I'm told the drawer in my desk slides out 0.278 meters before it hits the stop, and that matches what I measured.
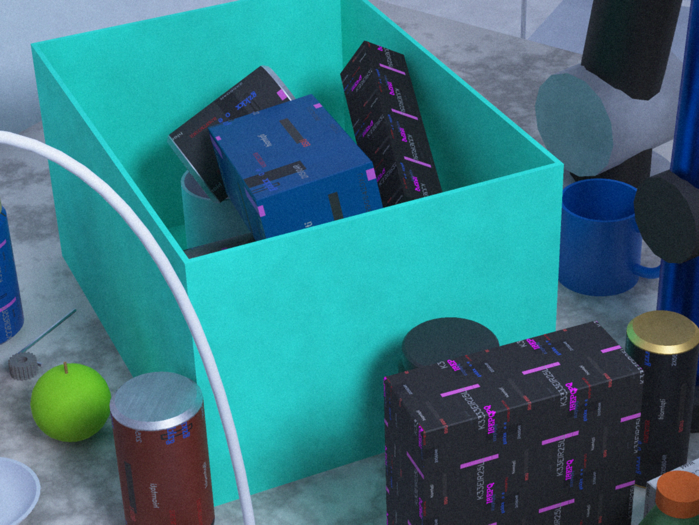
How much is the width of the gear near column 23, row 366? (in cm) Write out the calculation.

Depth ≈ 135.3 cm
Edges: (9, 368), (36, 364)
Apparent size = √((36 - 9)² + (368 - 364)²) = 27 px
Focal length ≈ 1600 px
Actual size = depth × apparent size / focal length = 135.3 × 27 / 1600 = 2.3 cm
